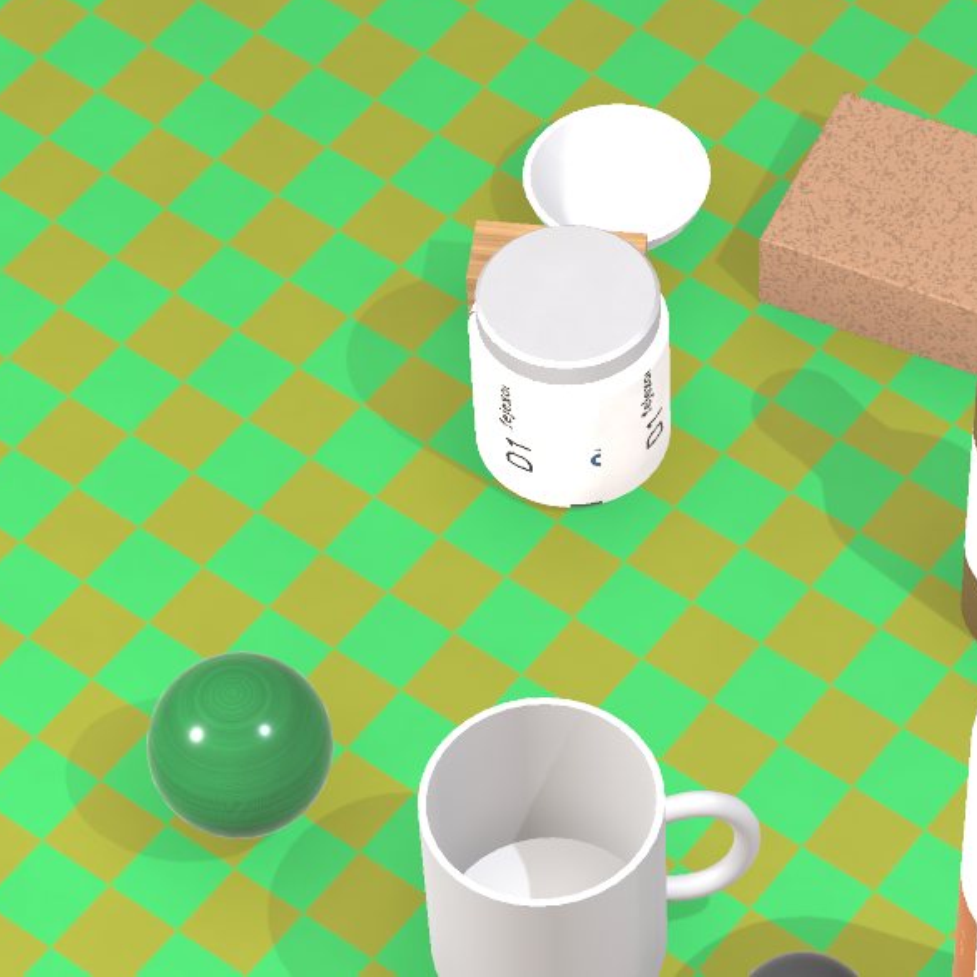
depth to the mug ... 1.75 metres
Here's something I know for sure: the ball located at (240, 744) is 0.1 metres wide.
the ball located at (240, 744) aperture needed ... 0.1 metres
